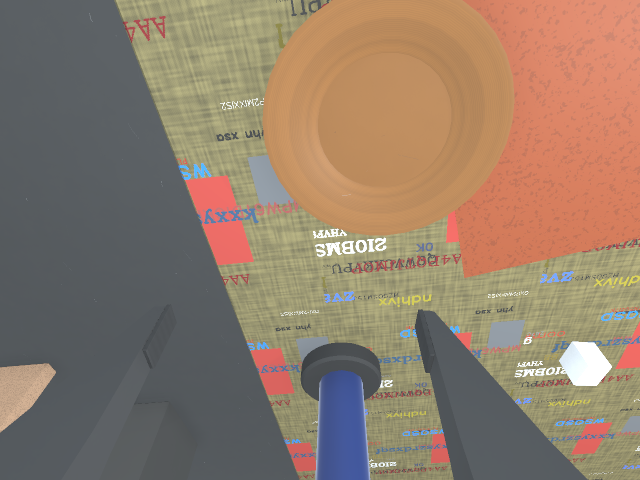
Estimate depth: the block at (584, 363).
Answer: about 36.4 cm
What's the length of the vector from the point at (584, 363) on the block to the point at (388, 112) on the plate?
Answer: about 33.2 cm
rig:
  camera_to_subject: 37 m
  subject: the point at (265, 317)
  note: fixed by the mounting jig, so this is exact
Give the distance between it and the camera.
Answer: 37 m can't be right. It looks like about 37.3 cm.
